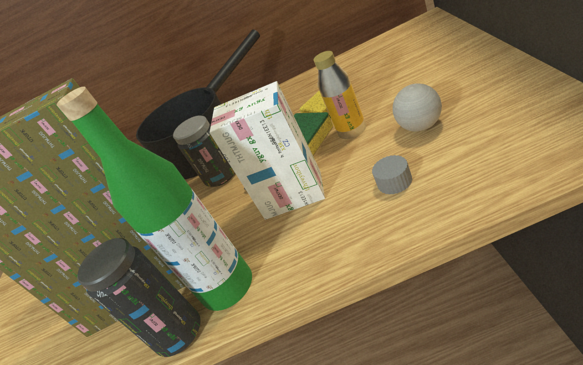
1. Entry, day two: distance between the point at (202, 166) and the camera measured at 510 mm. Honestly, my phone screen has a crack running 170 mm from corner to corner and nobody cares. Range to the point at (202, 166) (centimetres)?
51
